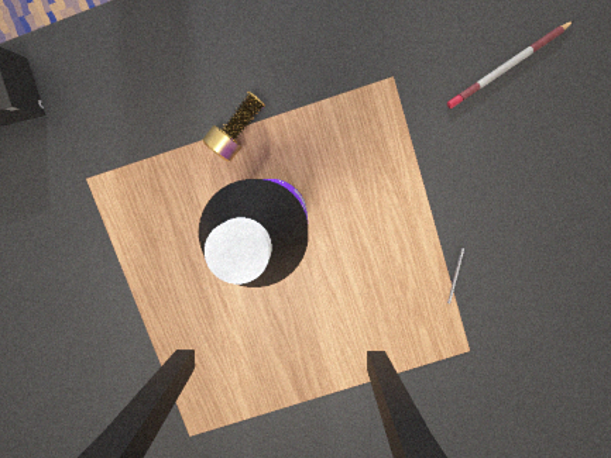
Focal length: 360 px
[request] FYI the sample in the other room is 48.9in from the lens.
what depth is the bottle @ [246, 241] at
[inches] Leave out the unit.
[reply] 6.6
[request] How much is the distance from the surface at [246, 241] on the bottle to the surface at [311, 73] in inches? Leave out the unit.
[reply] 9
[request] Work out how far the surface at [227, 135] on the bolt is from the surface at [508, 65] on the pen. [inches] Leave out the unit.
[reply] 10.3
